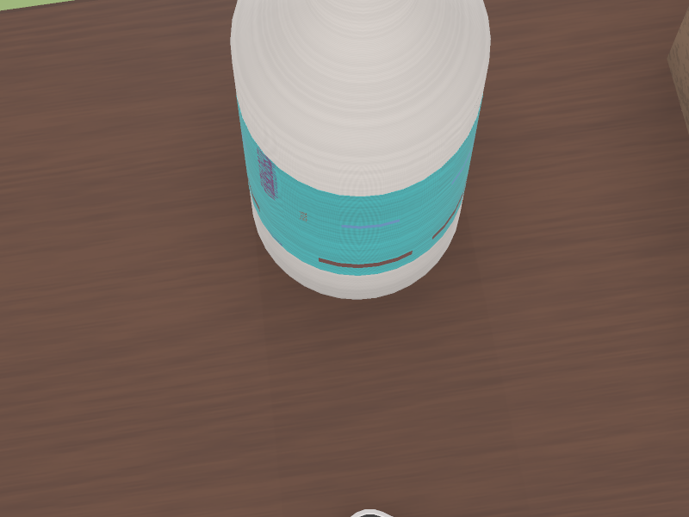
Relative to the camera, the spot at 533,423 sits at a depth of 0.912m.
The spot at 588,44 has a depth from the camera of 0.944m.
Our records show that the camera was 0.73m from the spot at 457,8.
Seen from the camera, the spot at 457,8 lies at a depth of 0.73m.
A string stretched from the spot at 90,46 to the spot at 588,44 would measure 0.184m.
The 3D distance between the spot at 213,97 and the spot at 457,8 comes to 0.229m.
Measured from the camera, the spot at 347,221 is 0.812m away.
